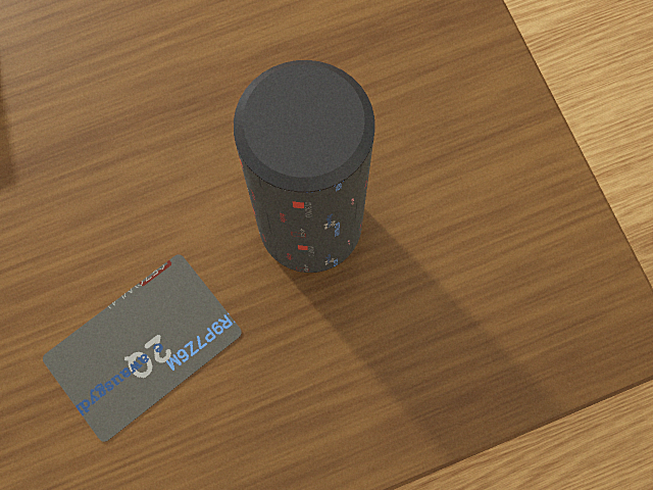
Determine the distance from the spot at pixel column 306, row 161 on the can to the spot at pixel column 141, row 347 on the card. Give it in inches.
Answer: 6.5 inches
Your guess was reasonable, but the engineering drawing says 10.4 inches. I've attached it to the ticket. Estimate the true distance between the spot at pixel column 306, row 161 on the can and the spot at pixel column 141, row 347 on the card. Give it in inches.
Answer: 10.4 inches
